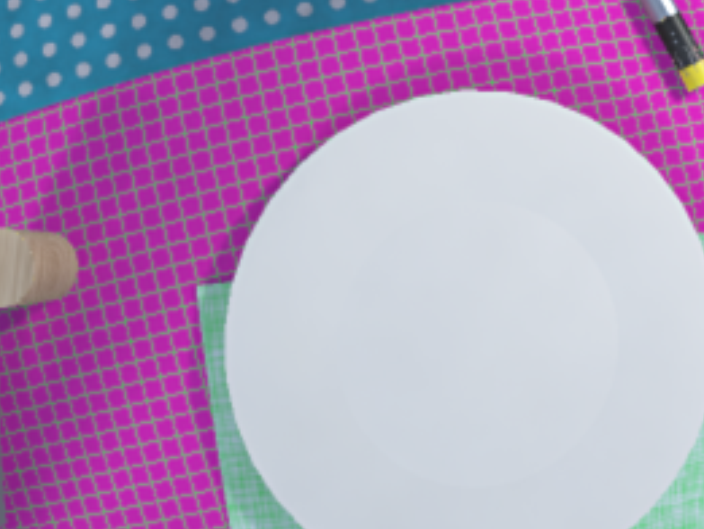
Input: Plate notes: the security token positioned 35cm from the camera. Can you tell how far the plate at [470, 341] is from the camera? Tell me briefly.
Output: The camera sees the plate at [470, 341] at a depth of 38cm.
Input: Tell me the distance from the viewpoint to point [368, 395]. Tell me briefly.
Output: Relative to the camera, point [368, 395] sits at a depth of 37.9cm.
